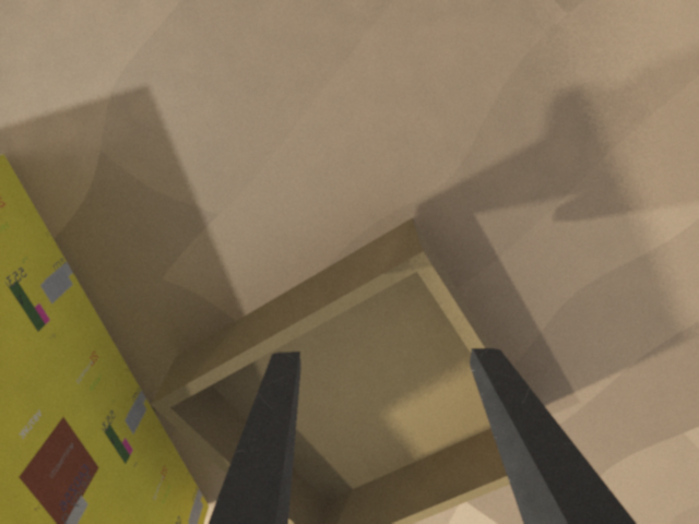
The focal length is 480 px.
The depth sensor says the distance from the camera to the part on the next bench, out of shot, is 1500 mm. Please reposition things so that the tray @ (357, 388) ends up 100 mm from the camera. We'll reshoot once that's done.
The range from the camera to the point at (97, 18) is 123 mm.
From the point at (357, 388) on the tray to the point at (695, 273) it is 119 mm.
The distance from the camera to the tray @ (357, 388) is 174 mm.
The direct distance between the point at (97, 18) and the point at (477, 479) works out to 184 mm.
